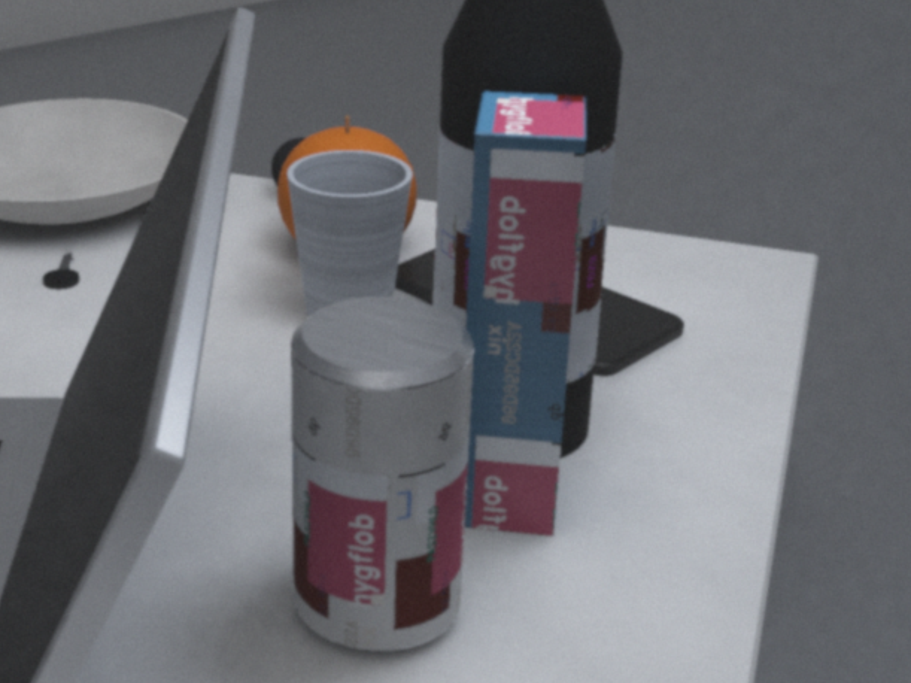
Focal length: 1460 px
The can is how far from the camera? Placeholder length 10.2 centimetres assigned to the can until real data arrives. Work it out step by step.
Real size ≈ 13.2 cm
Endpoints: (381, 297), (381, 650)
Size in pixels = 650 - 297 = 353 px
Distance from the camera = focal length · real size / size in pixels = 1460 · 13.2 / 353 = 54.6 cm
